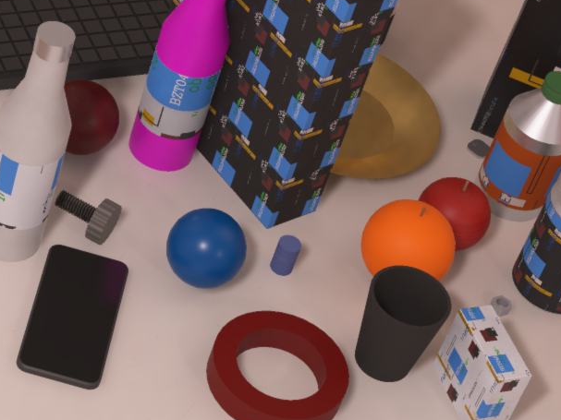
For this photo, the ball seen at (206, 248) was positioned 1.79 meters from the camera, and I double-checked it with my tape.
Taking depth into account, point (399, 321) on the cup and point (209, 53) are 0.29 meters apart.
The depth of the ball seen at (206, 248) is 1.79 meters.
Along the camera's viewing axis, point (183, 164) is 1.93 meters out.
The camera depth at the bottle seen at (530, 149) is 1.94 meters.
